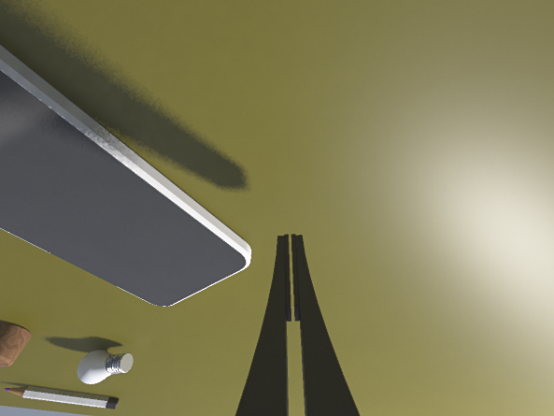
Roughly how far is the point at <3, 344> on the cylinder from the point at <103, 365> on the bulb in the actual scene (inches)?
I get 2.5 in.

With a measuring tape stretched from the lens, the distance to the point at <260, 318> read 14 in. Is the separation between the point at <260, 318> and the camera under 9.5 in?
No

